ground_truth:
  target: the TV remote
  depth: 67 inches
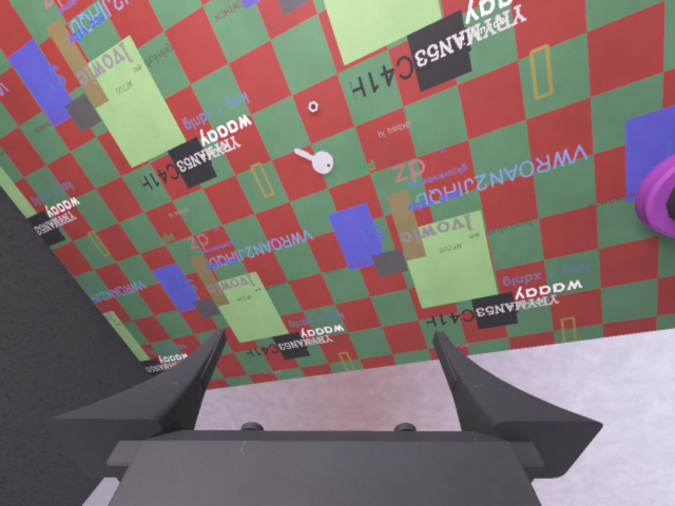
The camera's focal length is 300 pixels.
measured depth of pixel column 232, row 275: 18 inches.
